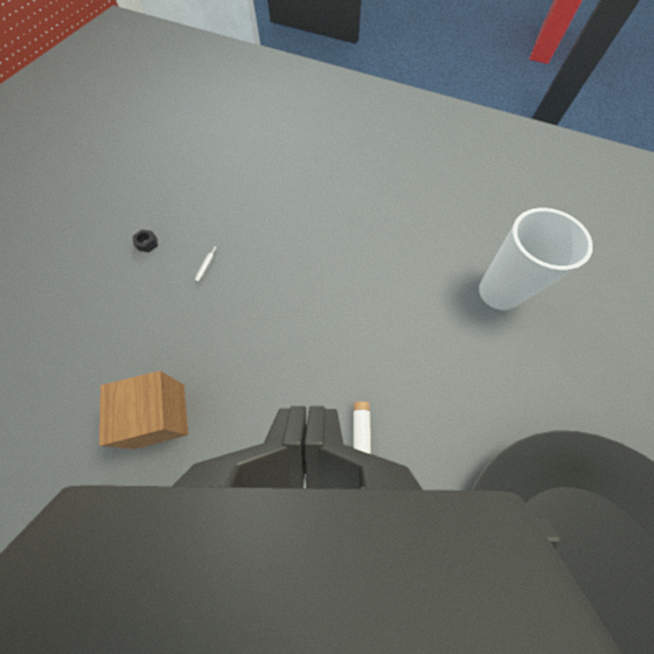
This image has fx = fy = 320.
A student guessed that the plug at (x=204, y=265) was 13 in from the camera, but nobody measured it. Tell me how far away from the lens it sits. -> 16 in.
